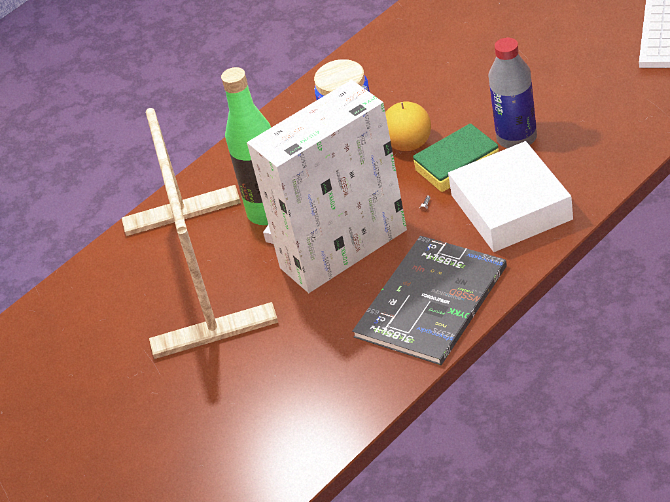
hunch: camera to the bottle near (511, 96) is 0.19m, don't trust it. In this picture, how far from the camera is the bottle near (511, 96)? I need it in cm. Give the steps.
True span ≈ 5.5 cm
Edge pixels: (490, 95), (532, 89)
Apparent span = sqrt((532 - 490)^2 + (95 - 89)^2) = 42 px
Focal length ≈ 1650 px
Distance = focal length * true span / apparent span = 1650 * 5.5 / 42 = 216.1 cm
